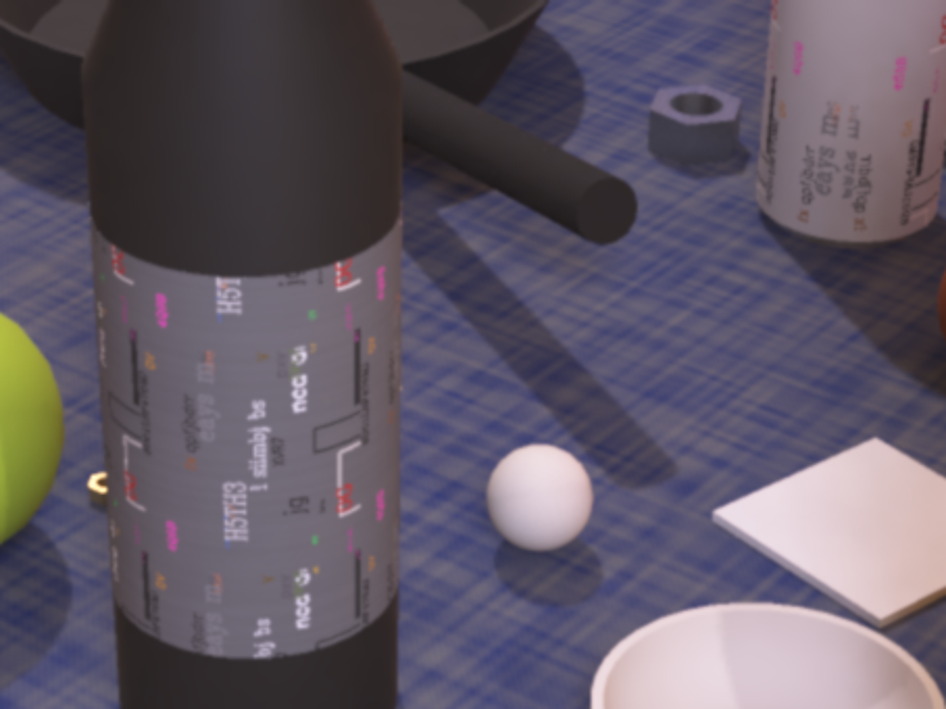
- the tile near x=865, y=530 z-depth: 33.1 in.
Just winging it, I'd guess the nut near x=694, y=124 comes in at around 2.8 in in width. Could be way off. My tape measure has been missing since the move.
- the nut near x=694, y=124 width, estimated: 1.3 in.
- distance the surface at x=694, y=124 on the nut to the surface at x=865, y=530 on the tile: 10 in.
